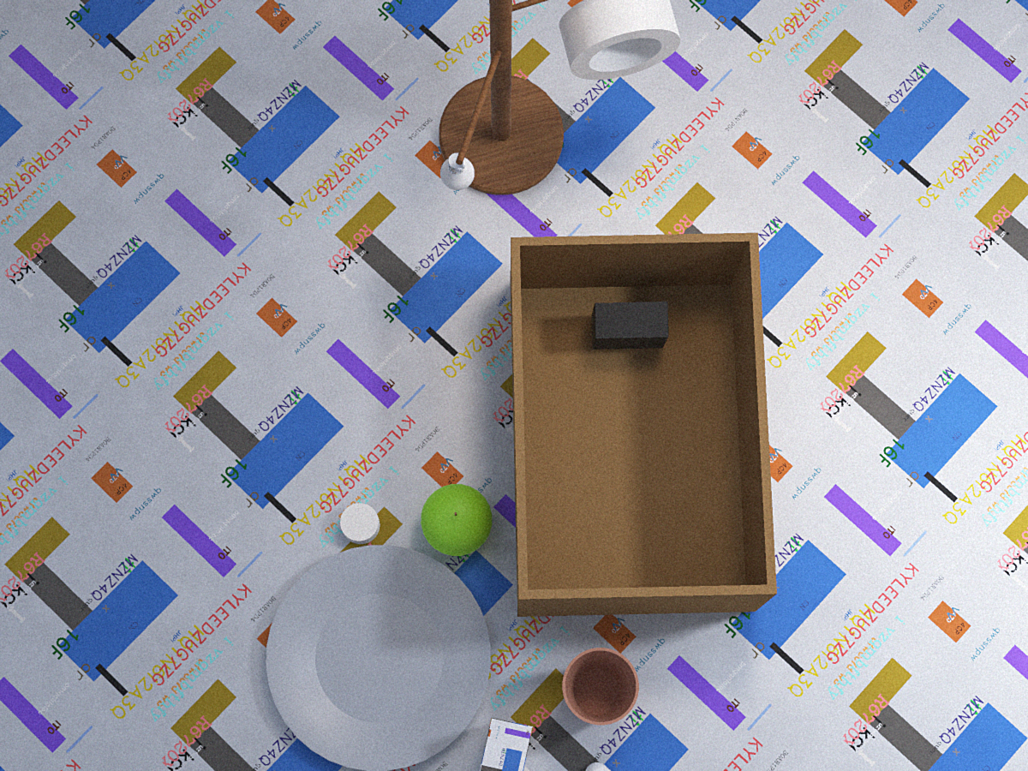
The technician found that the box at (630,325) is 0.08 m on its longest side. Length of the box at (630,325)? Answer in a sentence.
The stated value is 0.08 m.
